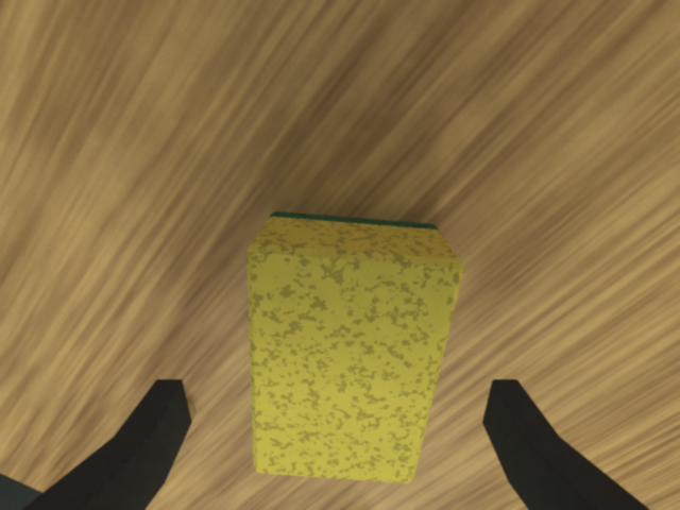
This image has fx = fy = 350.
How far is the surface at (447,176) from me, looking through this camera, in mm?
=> 135 mm
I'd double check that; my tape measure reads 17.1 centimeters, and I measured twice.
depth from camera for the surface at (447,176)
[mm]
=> 171 mm
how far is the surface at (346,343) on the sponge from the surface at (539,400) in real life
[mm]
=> 154 mm
